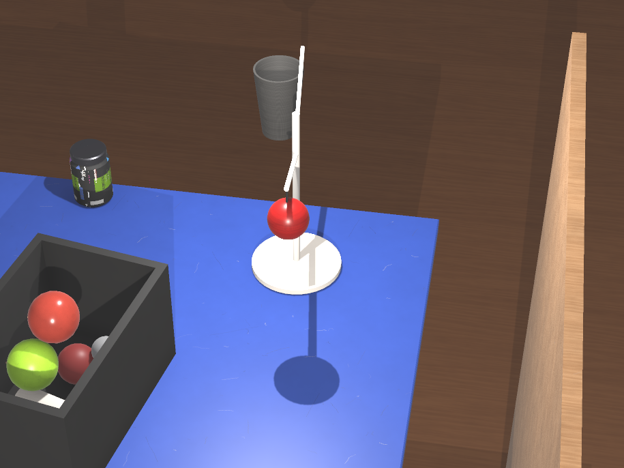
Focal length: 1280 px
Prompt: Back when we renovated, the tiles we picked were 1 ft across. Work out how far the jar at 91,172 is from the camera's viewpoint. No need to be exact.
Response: 7 ft

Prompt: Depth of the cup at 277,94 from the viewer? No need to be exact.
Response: 6 ft

